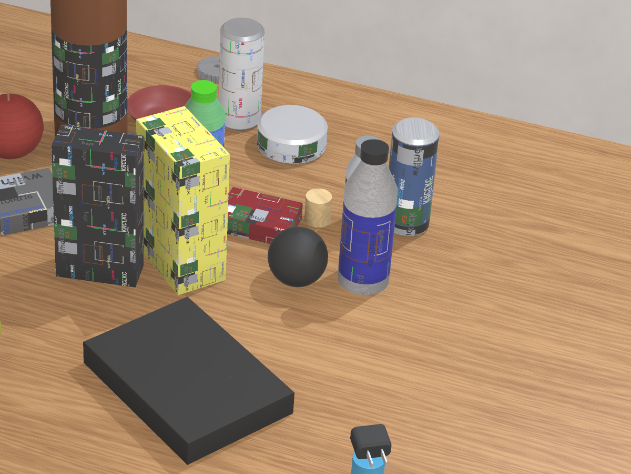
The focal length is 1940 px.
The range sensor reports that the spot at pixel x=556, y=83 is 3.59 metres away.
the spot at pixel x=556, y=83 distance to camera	3.59 metres
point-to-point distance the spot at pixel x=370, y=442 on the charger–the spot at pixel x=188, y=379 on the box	0.45 metres
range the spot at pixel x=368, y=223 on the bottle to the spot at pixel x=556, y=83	0.82 metres
